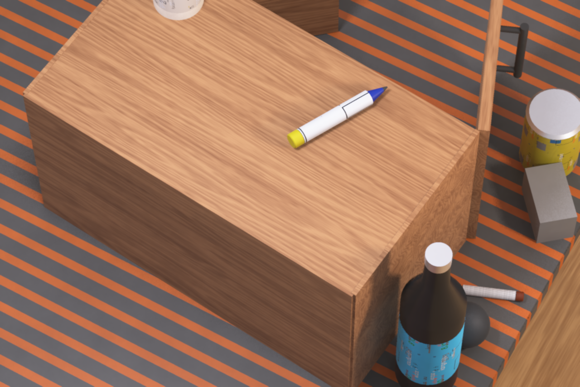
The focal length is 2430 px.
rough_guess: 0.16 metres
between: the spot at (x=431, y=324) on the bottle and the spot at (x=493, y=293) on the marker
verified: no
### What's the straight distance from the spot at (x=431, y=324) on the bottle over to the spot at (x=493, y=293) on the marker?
0.24 metres

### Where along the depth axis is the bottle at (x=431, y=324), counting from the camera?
2.74 metres

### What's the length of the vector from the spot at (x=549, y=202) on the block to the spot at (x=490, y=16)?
0.27 metres

